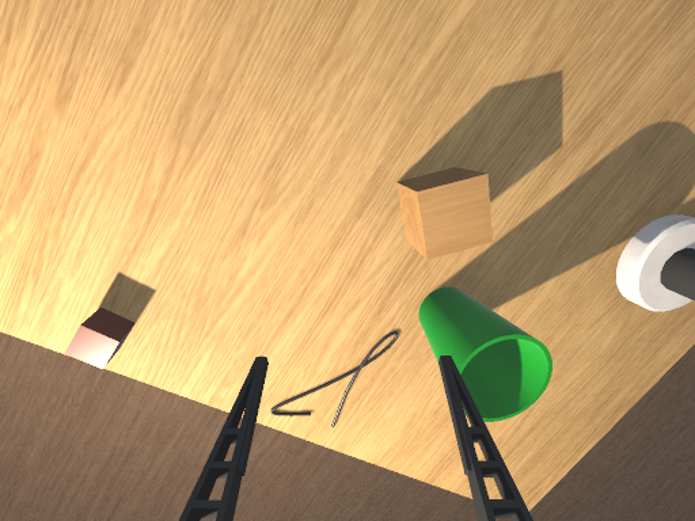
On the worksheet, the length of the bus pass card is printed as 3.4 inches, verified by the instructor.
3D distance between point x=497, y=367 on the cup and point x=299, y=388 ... 6.8 inches
